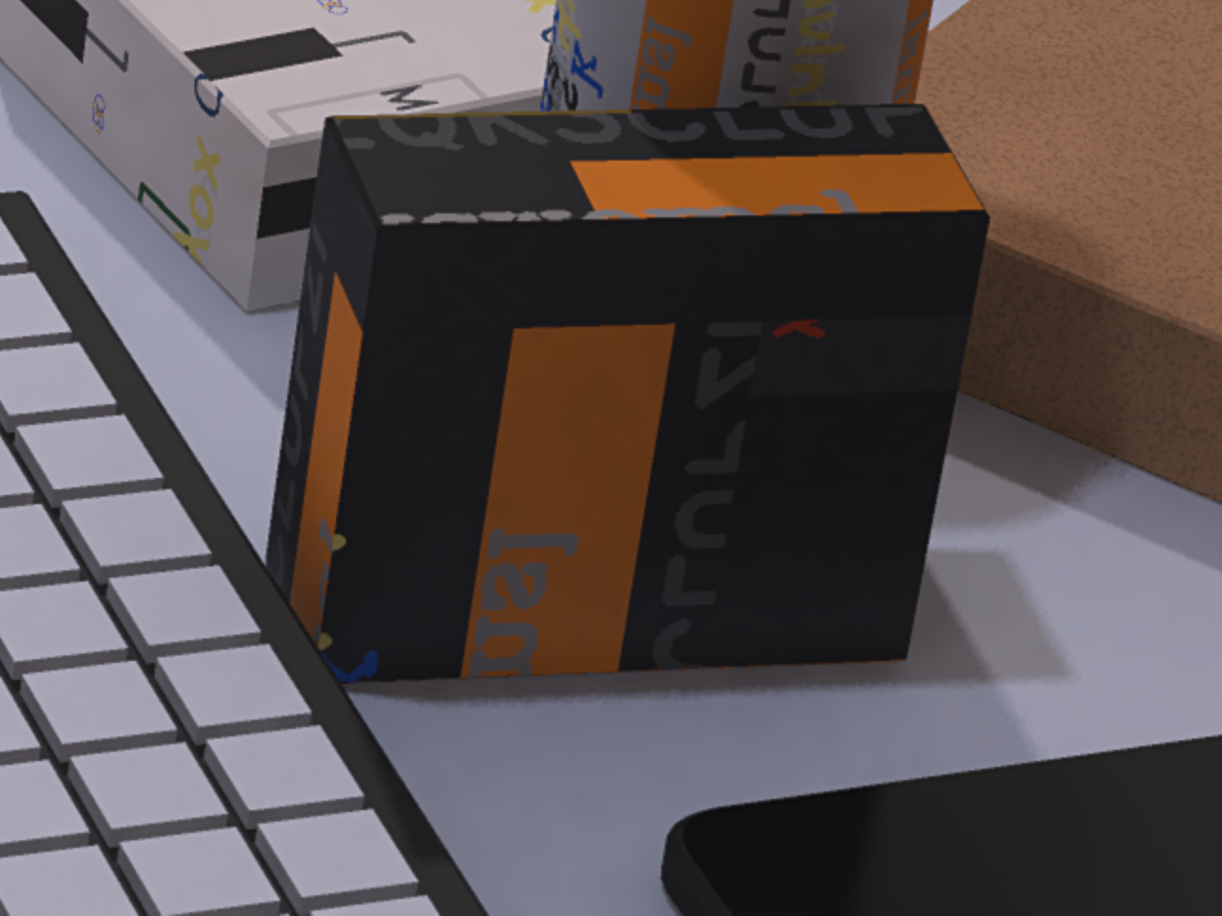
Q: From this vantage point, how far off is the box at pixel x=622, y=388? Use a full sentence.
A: The scene depth at the box at pixel x=622, y=388 is 100 centimeters.
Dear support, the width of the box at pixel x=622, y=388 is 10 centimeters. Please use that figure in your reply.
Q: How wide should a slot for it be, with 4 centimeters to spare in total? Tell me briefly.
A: Going by the figure you gave, it's 14 centimeters.
